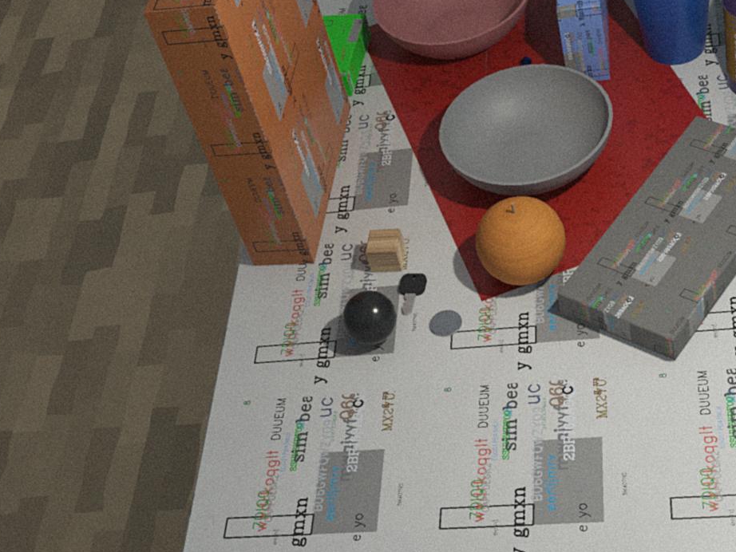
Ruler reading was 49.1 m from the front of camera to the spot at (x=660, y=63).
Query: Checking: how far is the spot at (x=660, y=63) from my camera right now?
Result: That 49.1 m doesn't fit this picture. I'd estimate 49.1 inches.
